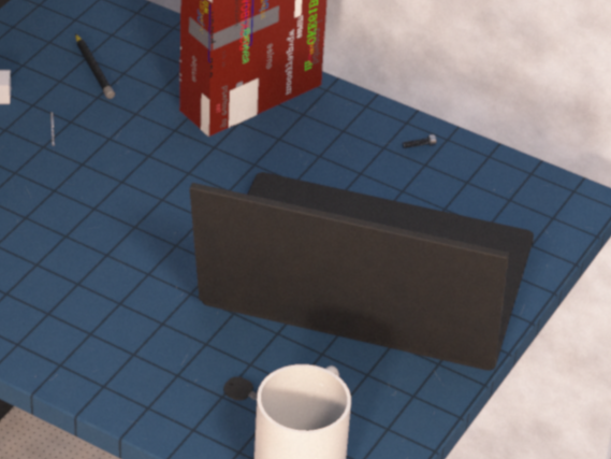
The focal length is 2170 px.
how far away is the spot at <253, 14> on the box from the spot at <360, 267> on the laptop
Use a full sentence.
Taking depth into account, the spot at <360, 267> on the laptop and the spot at <253, 14> on the box are 1.3 ft apart.
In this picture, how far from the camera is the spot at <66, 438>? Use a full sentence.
The distance from the camera to the spot at <66, 438> is 9.9 ft.
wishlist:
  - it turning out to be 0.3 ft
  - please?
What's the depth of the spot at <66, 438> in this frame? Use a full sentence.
Relative to the camera, the spot at <66, 438> sits at a depth of 9.9 ft.
